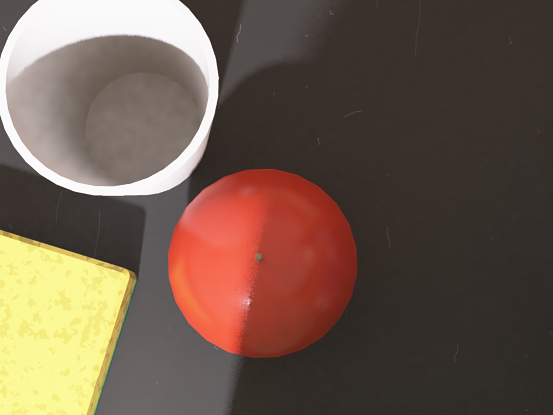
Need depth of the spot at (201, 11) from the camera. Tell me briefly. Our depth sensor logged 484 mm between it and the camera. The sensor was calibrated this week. The depth is 484 mm.
